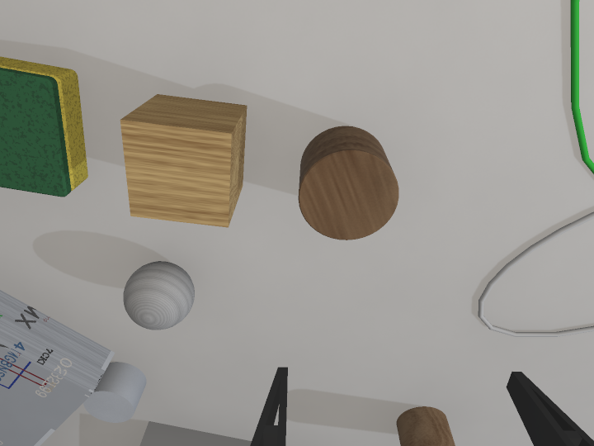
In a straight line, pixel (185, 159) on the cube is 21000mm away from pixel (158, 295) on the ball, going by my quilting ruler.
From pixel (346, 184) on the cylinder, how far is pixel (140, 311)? 131mm.
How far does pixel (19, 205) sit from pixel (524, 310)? 316mm.
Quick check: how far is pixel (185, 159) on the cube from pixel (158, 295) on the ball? That 21000mm doesn't fit this picture. I'd estimate 88mm.
